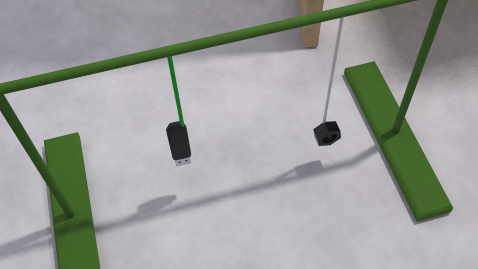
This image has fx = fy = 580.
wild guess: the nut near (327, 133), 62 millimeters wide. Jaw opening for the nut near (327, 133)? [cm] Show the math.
Depth ≈ 45.9 cm
Edges: (315, 138), (339, 128)
Apparent span = √((339 − 315)² + (138 − 128)²) = 26 px
Physical span = depth × apparent span ÷ focal length = 45.9 × 26 ÷ 580 = 2.1 cm
